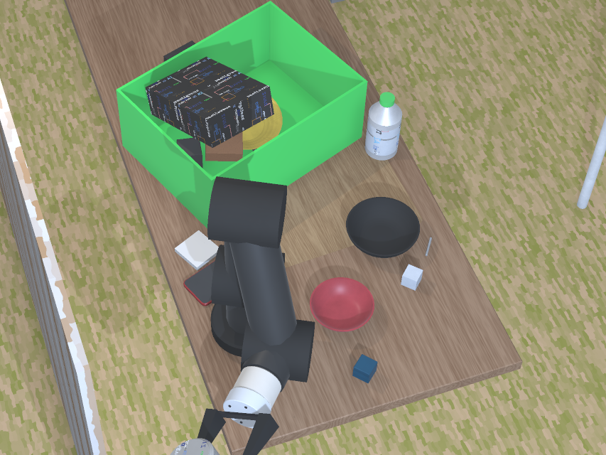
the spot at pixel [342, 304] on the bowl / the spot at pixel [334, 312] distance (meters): 0.02
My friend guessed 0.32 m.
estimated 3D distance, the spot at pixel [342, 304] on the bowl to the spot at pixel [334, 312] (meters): 0.02
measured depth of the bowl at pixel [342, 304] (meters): 2.47
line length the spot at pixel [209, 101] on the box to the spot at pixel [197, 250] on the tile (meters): 0.29
